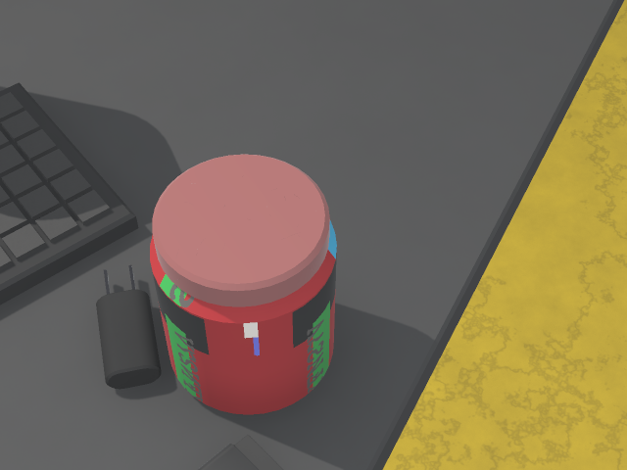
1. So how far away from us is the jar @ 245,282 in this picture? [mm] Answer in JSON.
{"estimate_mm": 399}
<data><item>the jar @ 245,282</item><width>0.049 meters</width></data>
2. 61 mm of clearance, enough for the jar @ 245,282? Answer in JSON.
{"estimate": true}
